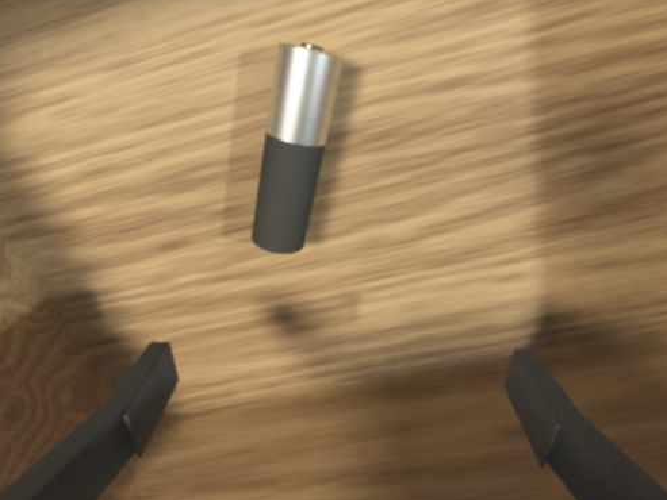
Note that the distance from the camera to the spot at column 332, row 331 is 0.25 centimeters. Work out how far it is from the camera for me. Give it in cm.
About 19.2 centimeters, going by the photo. Is 0.25 centimeters a typo?
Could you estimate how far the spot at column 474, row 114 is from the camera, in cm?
14.4 centimeters
